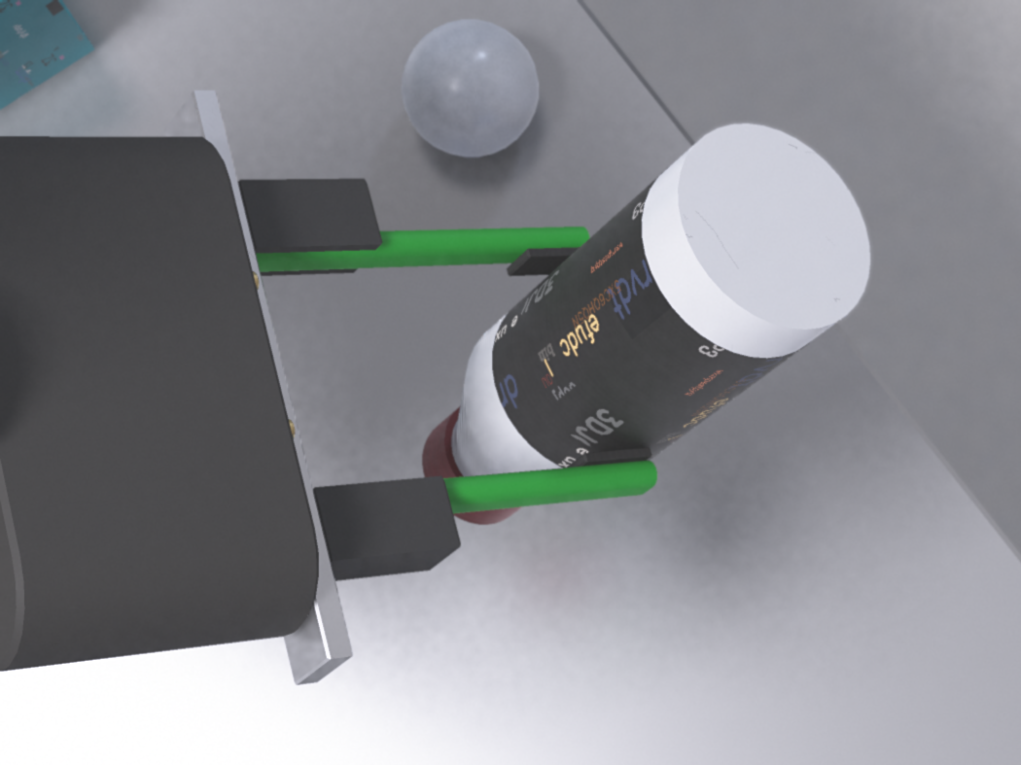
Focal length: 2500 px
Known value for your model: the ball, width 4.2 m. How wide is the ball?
That 4.2 m doesn't fit this picture. I'd estimate 4.2 centimetres.
